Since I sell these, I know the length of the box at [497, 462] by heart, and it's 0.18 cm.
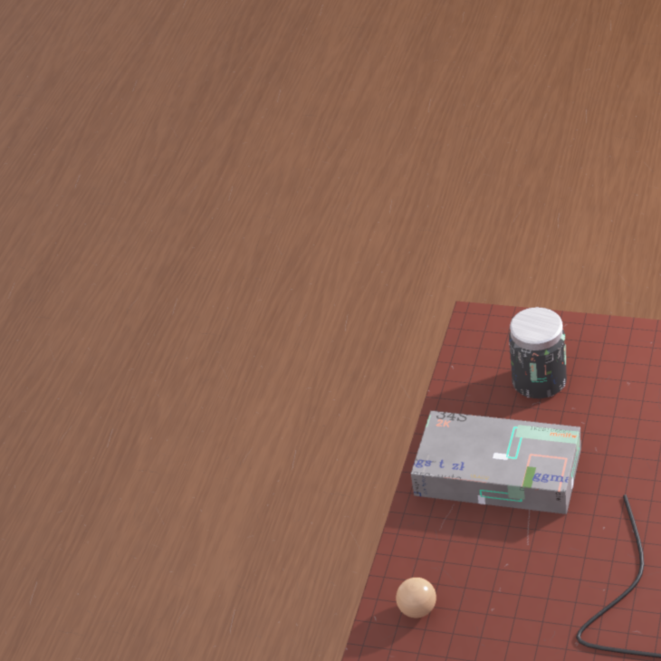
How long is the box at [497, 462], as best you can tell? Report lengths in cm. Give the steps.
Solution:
0.18 cm can't be right, so I'll go by the picture.
Depth ≈ 180.2 cm
Edges: (418, 451), (575, 470)
Size in pixels = √((575 - 418)² + (470 - 451)²) = 158 px
Focal length ≈ 1590 px
Actual size = depth · size in pixels / focal length = 180.2 · 158 / 1590 = 17.9 cm
